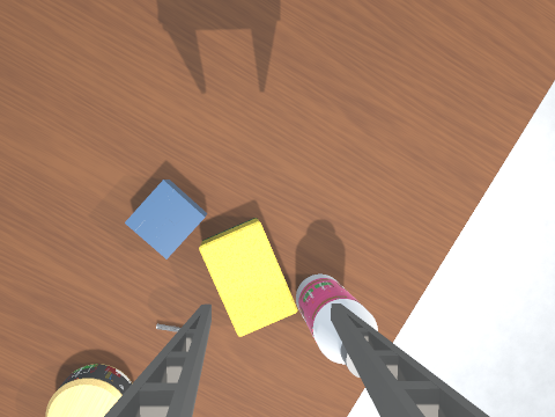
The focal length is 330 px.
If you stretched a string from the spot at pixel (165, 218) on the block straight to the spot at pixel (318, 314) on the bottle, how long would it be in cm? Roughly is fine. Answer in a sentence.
Going straight from the spot at pixel (165, 218) on the block to the spot at pixel (318, 314) on the bottle covers 17 cm.
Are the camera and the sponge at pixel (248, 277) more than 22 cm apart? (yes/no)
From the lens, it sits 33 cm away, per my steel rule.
yes
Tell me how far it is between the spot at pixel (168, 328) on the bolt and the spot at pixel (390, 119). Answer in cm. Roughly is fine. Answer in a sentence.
Measured in 3D, the distance from the spot at pixel (168, 328) on the bolt to the spot at pixel (390, 119) is 33 cm.
